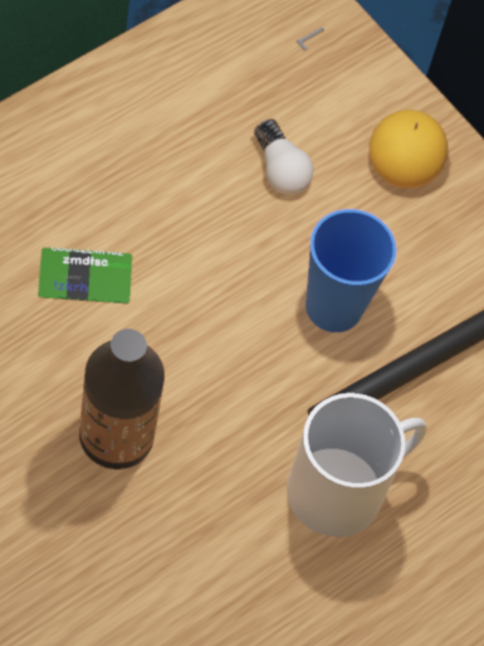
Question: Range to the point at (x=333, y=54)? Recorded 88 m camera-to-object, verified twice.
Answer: I think there's been a mix-up: it looks like 2.04 m, not 88 m.

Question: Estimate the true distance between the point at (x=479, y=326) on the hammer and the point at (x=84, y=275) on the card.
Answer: 0.37 m.

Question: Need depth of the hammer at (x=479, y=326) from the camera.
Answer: 1.88 m.

